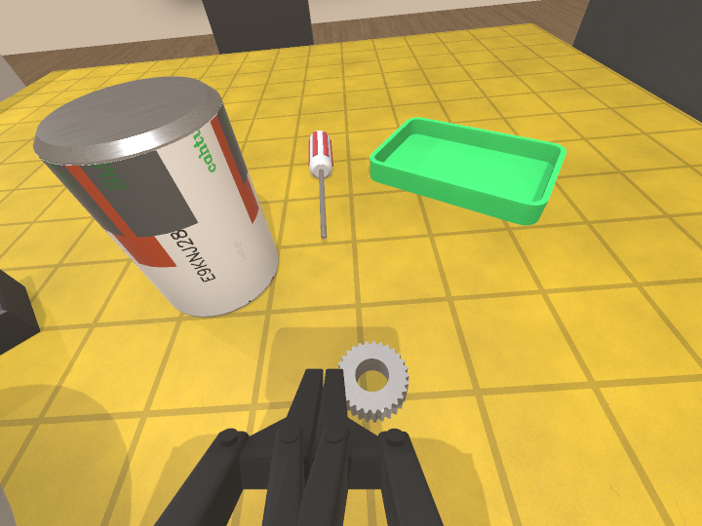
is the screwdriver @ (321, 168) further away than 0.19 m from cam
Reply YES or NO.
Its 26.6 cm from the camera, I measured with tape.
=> YES
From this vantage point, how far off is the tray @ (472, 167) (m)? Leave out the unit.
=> 0.268
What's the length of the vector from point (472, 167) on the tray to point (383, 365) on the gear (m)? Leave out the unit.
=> 0.197
